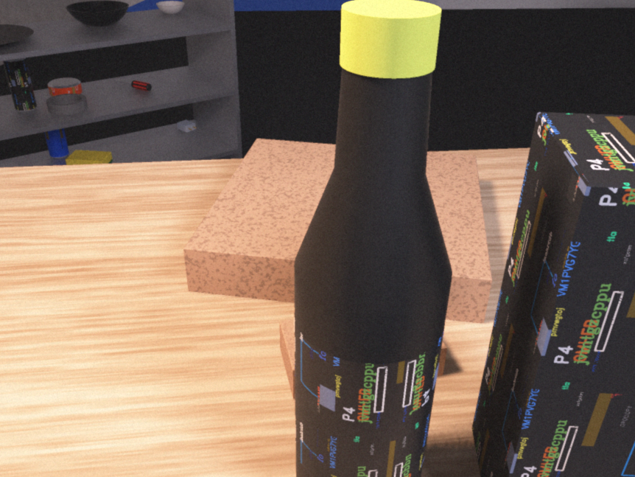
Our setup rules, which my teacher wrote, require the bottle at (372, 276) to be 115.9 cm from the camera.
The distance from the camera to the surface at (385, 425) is 23.9 cm.
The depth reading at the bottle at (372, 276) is 20.7 cm.
